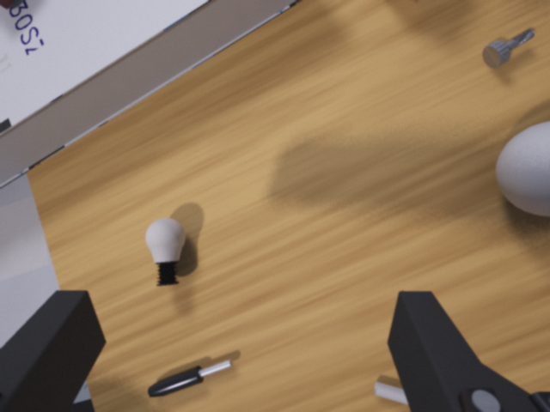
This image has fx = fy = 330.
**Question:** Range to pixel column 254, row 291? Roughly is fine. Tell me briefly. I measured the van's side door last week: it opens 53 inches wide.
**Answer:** About 7 inches.

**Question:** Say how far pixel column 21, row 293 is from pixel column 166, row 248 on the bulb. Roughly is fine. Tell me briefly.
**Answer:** Estimated: 4 inches.

